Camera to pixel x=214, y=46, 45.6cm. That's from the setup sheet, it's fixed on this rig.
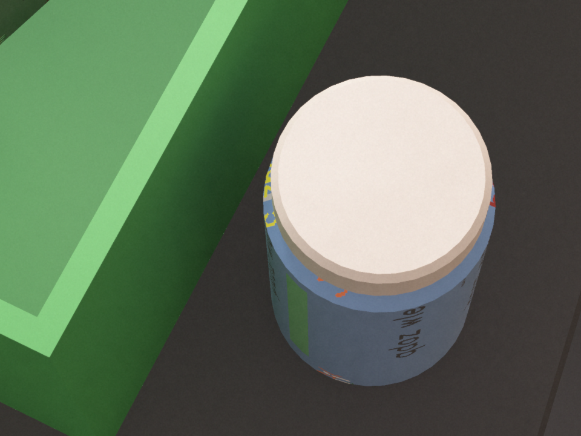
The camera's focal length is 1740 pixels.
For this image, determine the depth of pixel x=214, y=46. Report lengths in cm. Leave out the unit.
45.6

